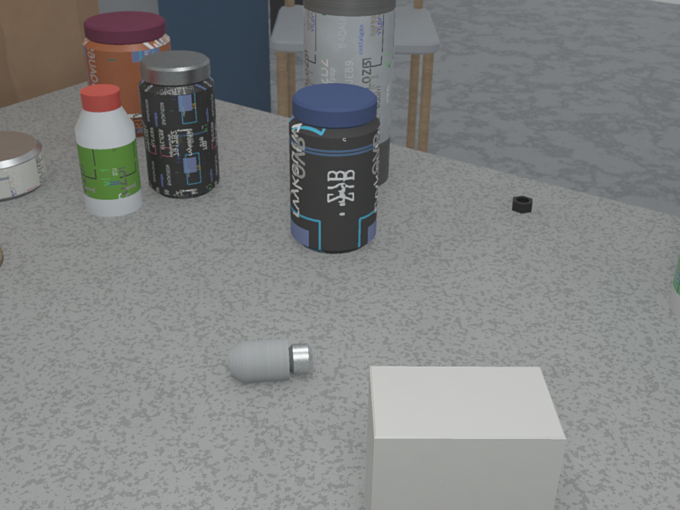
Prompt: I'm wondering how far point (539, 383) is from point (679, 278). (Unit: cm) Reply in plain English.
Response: The Euclidean distance from point (679, 278) to point (539, 383) measures 23.6 cm.

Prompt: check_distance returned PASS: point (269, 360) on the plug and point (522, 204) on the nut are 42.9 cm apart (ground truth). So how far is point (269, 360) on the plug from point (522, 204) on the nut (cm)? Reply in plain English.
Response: Straight-line distance, point (269, 360) on the plug to point (522, 204) on the nut: 42.9 cm.

